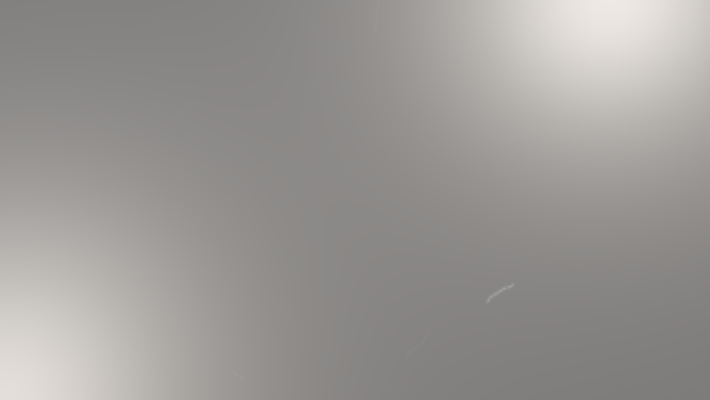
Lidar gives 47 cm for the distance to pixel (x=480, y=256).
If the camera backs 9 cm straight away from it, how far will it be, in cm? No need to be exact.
Going by the figure you gave, it's 56 cm.

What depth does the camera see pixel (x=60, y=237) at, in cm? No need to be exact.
Depth: 45 cm.

